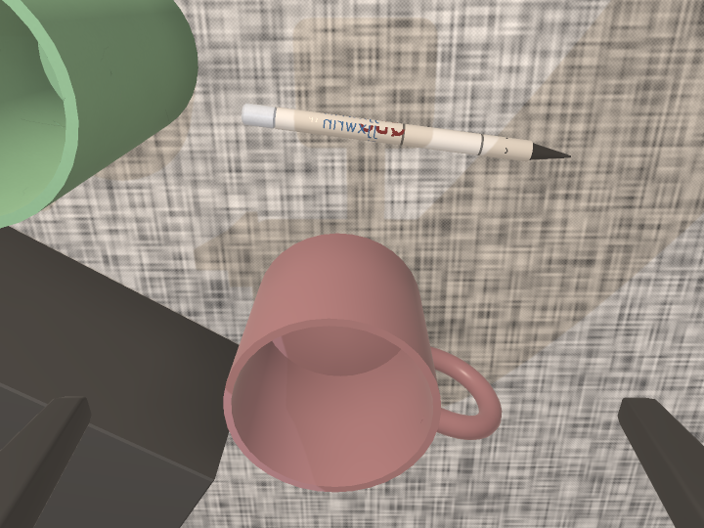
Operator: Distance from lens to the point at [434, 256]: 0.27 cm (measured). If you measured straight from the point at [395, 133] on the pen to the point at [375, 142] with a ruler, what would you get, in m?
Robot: 0.013 m
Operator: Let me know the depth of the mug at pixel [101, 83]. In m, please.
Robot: 0.148 m
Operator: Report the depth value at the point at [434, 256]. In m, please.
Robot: It looks closer to 0.273 m, so I'd double-check that 0.27 cm.
